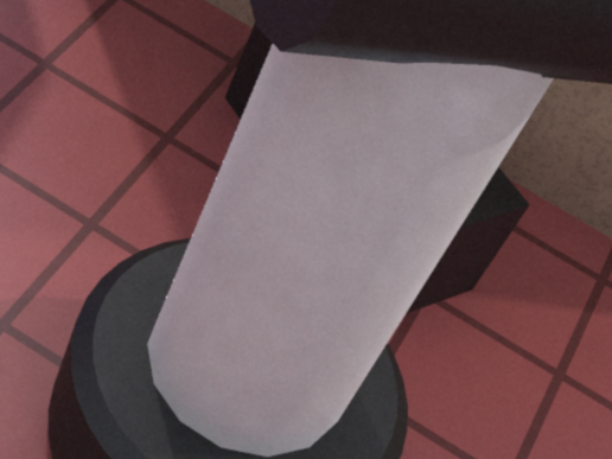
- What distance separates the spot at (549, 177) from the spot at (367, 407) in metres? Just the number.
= 0.138
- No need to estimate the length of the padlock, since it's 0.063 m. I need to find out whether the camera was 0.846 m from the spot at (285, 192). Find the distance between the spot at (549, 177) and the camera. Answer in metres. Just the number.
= 0.437
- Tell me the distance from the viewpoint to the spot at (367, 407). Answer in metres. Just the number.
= 0.326
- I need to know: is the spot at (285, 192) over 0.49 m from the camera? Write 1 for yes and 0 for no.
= 0
